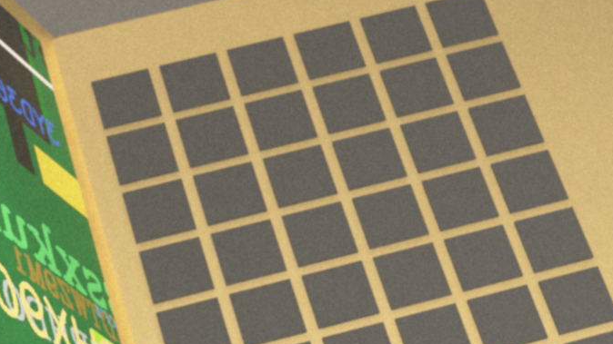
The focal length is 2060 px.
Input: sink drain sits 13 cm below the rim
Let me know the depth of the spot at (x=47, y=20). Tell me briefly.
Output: Around 59 cm.
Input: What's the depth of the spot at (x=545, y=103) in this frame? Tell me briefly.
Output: About 55.3 cm from the camera.
